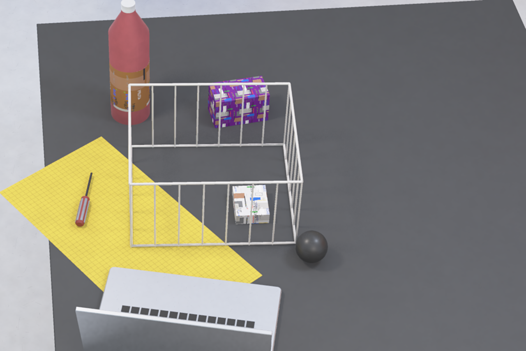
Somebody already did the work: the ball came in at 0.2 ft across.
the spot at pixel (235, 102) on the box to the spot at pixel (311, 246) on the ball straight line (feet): 1.4
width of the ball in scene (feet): 0.2
